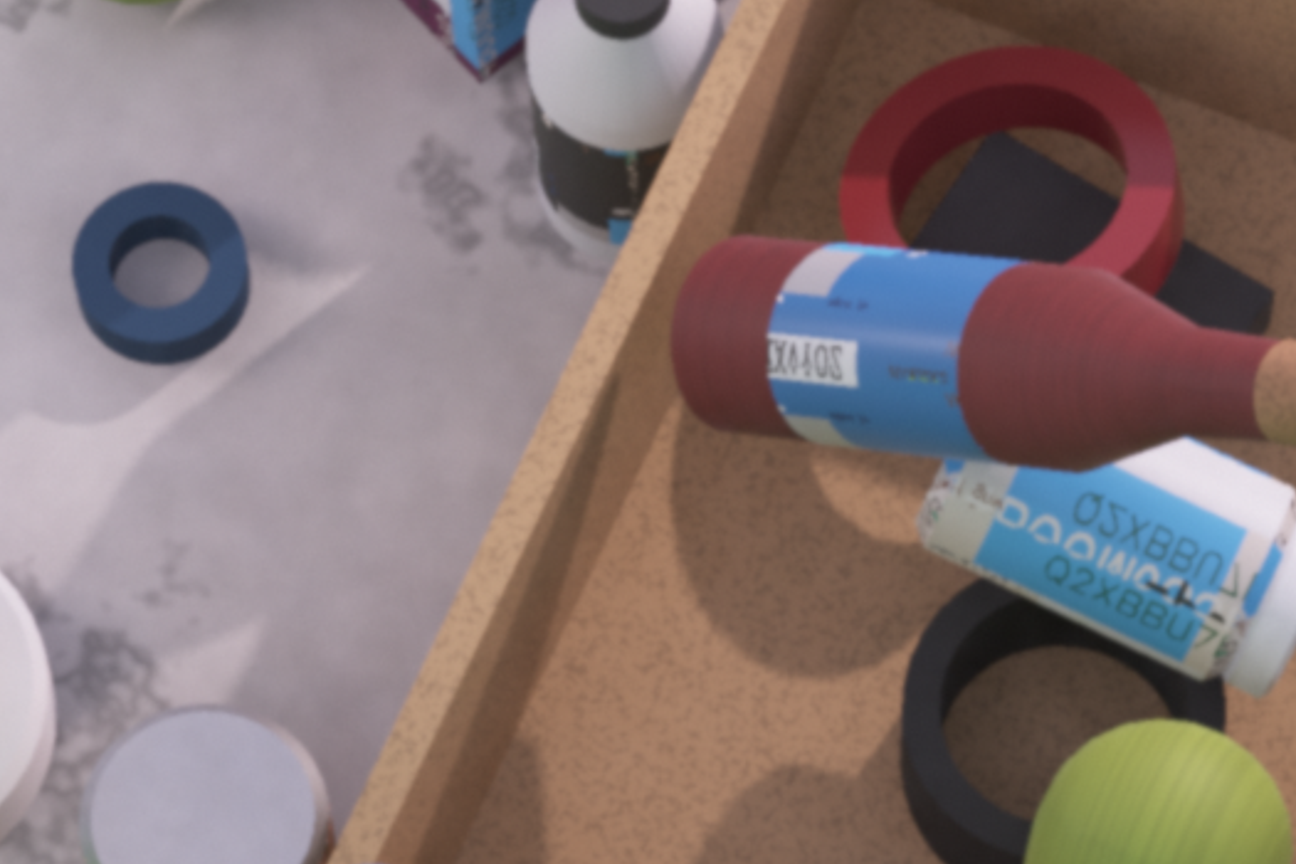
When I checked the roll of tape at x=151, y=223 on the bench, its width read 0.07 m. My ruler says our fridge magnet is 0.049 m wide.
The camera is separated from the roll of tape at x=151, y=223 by 3.03 m.
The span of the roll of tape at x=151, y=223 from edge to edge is 0.07 m.
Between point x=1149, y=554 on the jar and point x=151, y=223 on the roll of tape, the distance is 0.46 m.
